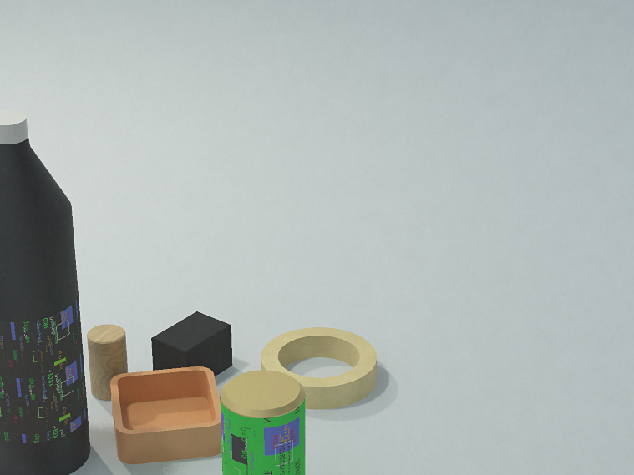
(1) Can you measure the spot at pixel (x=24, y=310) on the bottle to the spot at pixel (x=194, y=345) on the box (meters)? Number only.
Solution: 0.23
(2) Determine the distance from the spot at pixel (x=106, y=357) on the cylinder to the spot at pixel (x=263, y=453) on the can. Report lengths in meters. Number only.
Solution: 0.26
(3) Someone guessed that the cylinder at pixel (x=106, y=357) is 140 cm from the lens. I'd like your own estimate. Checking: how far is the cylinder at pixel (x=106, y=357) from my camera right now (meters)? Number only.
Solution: 1.41
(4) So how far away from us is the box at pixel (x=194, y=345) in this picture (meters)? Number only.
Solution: 1.43
